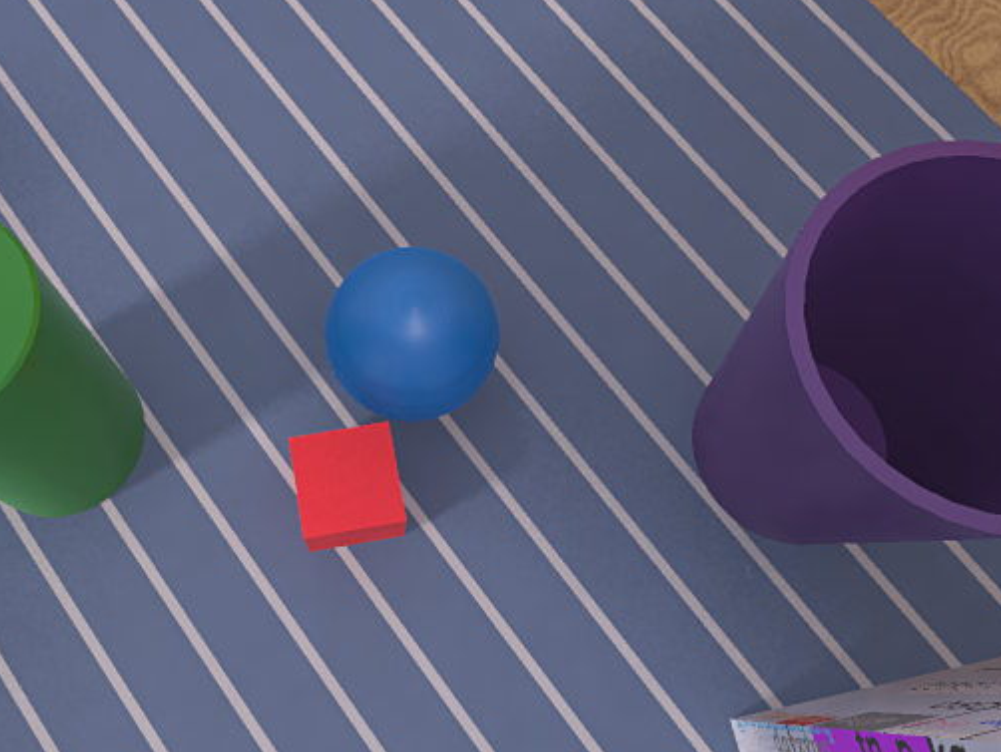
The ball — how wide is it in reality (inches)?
1.5 inches
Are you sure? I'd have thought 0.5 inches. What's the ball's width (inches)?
1.5 inches
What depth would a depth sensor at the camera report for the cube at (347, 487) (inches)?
8.5 inches
